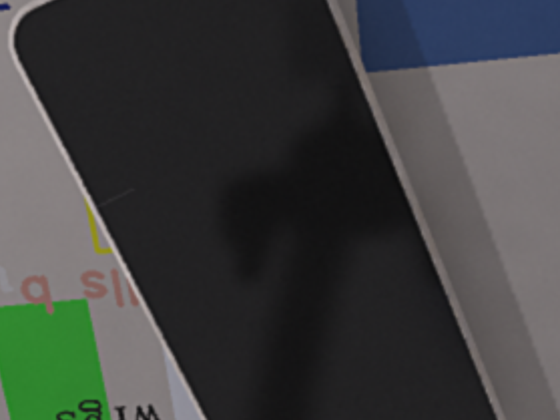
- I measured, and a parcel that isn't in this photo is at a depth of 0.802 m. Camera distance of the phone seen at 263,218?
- Approximately 0.166 m.
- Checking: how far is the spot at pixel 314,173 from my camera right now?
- 0.162 m or so.
